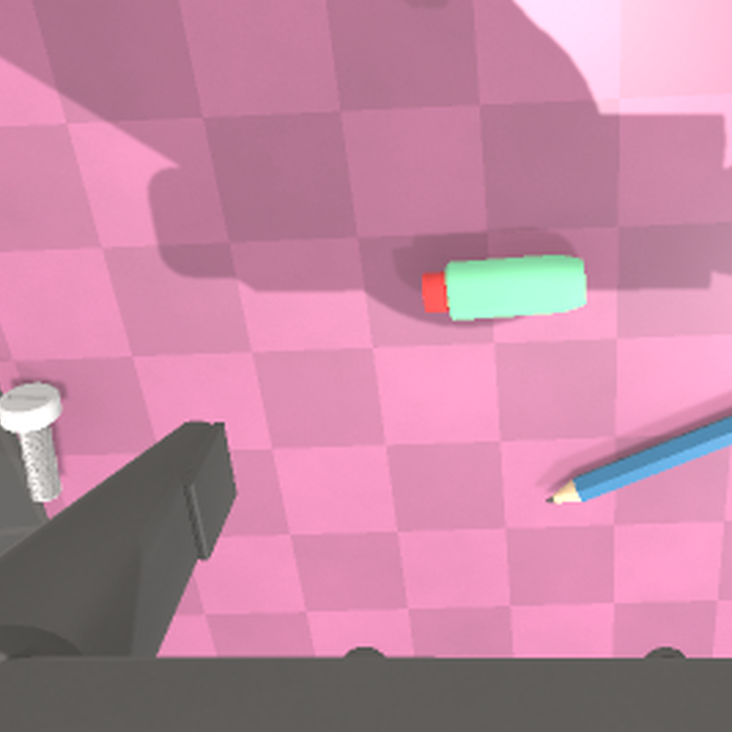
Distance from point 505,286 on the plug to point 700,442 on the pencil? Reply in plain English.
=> Straight line: 76 mm.
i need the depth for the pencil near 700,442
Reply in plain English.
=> I'd estimate 228 mm.
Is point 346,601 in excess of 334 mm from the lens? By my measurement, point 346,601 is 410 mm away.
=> Yep.
